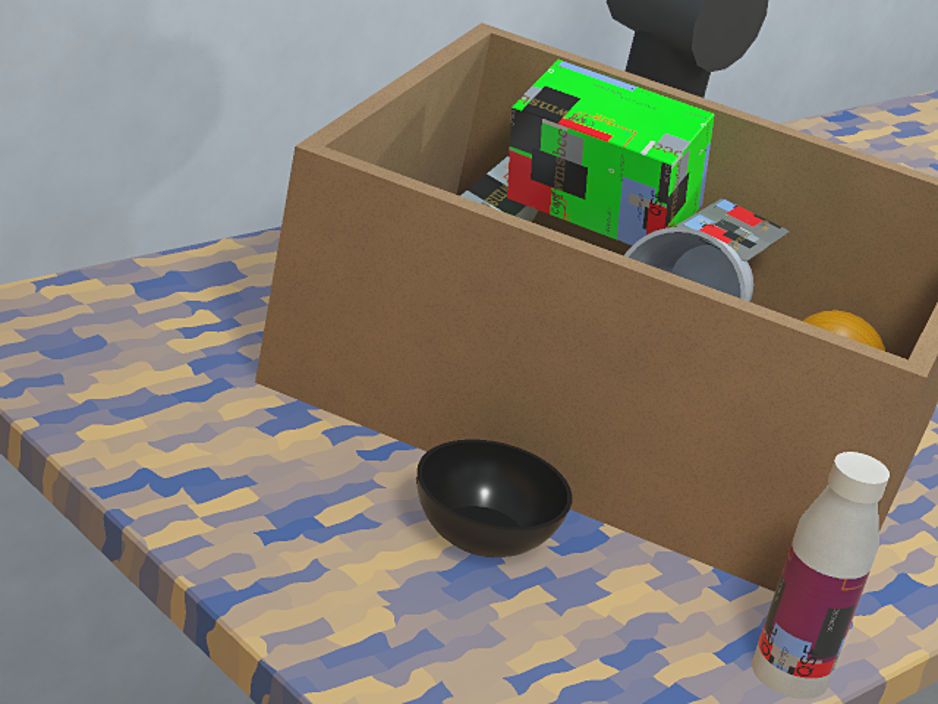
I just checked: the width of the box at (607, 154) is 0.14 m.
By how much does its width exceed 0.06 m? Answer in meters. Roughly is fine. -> 0.08 m
